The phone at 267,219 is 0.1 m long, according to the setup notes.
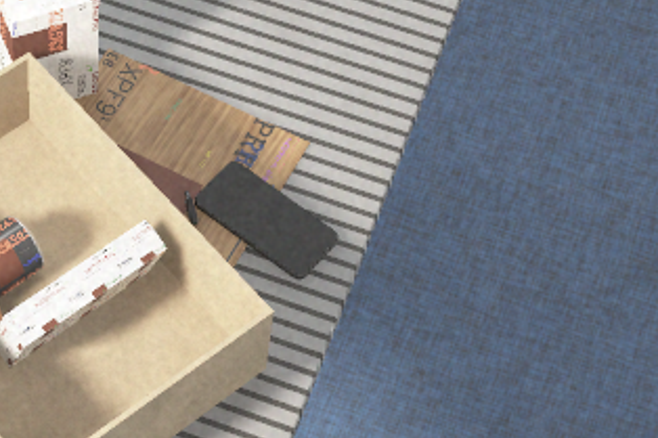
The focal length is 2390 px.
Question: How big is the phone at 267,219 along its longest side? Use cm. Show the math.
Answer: True span ≈ 10.0 cm (from the question)
There's nothing to calculate: the length is 10.0 cm.
